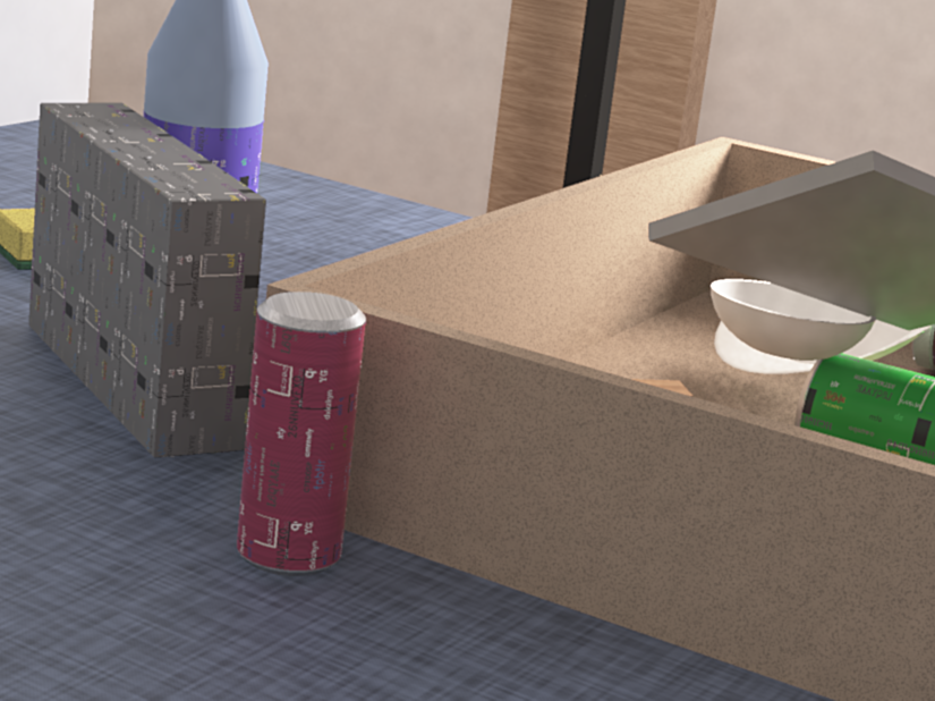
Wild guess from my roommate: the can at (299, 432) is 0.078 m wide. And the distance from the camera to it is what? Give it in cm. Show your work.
Physical size ≈ 5.2 cm
Edges: (247, 428), (353, 439)
Apparent size = √((353 − 247)² + (439 − 428)²) = 107 px
Focal length ≈ 2070 px
Distance = focal length × physical size / apparent size = 2070 × 5.2 / 107 = 100.6 cm
